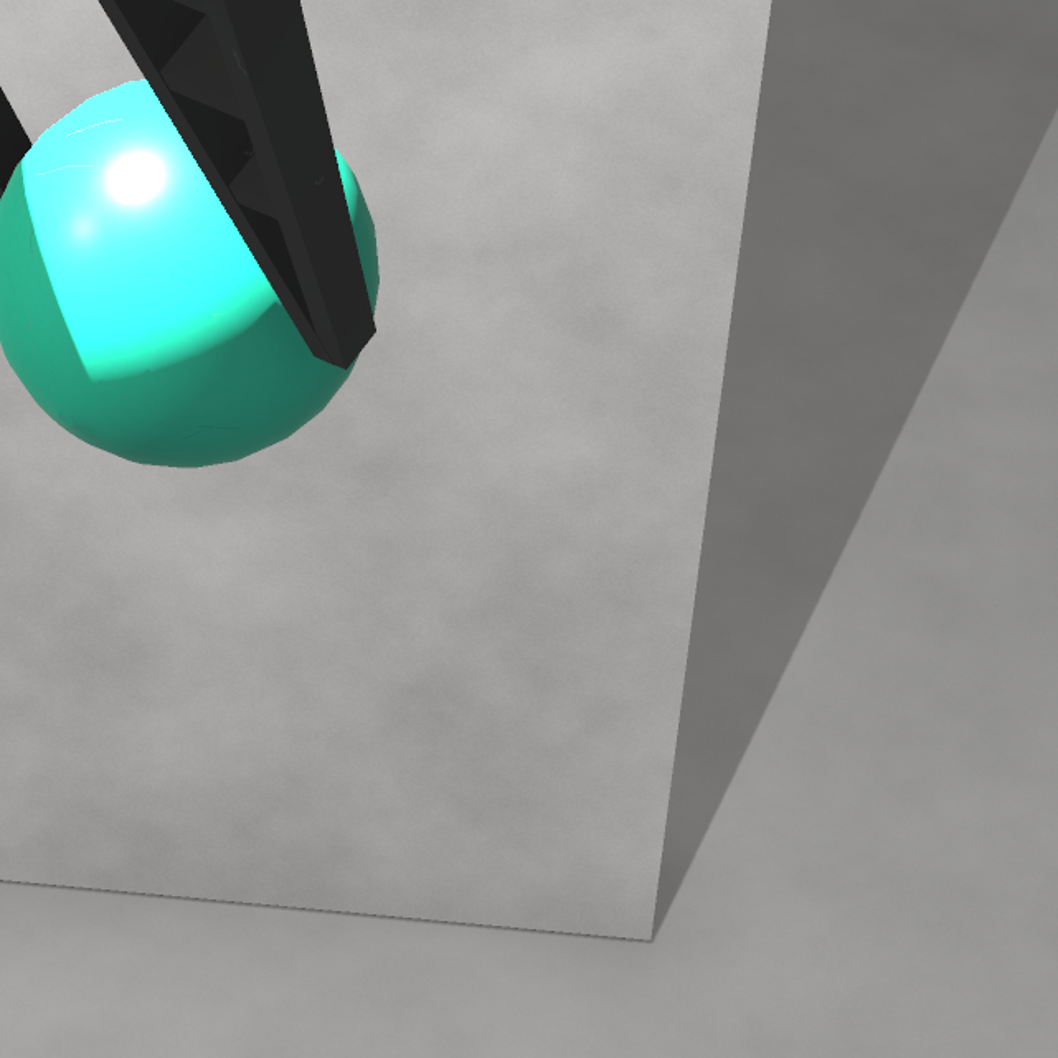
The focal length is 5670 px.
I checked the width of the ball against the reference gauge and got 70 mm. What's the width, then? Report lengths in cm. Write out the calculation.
Real size ≈ 7.0 cm (your figure)
Answer: 7.0 cm
